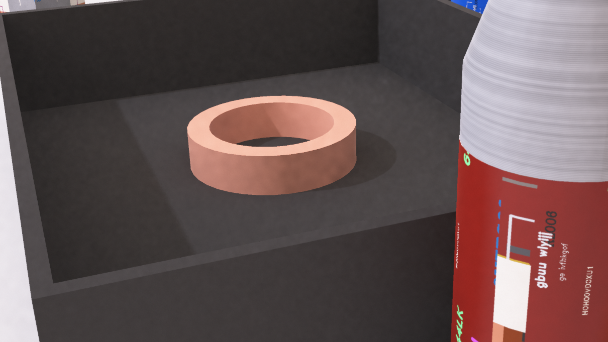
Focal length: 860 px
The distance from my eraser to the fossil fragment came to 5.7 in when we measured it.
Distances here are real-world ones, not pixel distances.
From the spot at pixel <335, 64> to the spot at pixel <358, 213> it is 10.4 in.
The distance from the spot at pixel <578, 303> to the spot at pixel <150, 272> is 5.1 in.
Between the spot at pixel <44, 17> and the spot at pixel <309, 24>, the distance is 7.9 in.
